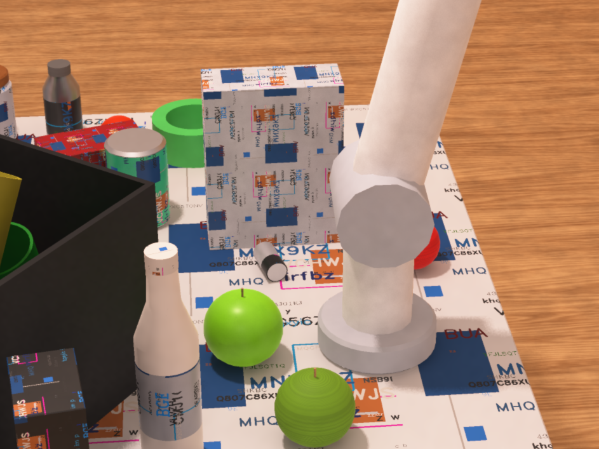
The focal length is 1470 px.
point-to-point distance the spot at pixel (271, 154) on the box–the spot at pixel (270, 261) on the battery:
0.13 m
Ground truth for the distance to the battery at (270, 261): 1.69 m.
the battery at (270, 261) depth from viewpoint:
1.69 m
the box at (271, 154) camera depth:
1.7 m
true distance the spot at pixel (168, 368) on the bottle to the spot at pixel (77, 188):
0.25 m
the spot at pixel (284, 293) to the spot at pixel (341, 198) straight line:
0.25 m
